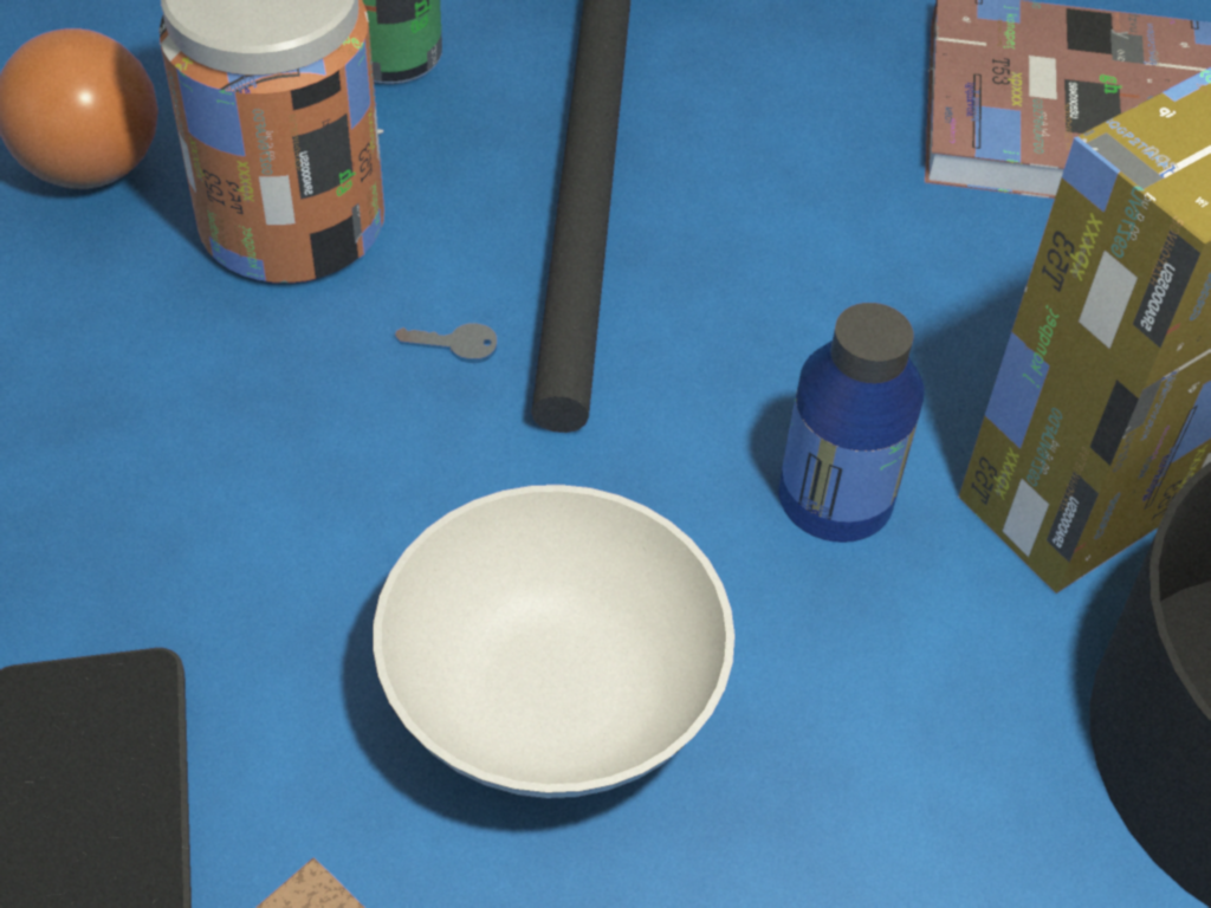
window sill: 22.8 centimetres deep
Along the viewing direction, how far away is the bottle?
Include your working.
True size ≈ 4.8 cm
Endpoints: (793, 409), (913, 434)
Apparent size = sqrt((913 - 793)^2 + (434 - 409)^2) = 123 px
Focal length ≈ 1790 px
Distance from the camera = focal length * true size / apparent size = 1790 * 4.8 / 123 = 69.9 cm
